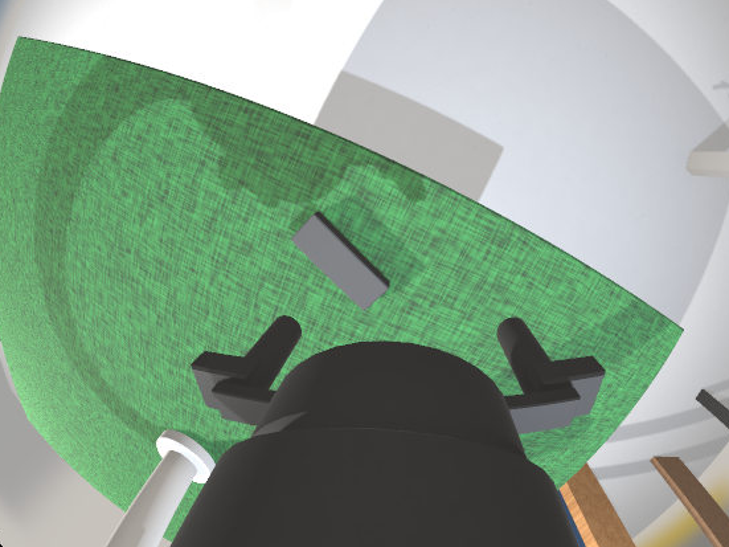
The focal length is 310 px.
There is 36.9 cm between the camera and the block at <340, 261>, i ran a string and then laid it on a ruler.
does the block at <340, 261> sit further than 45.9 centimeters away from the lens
Nope
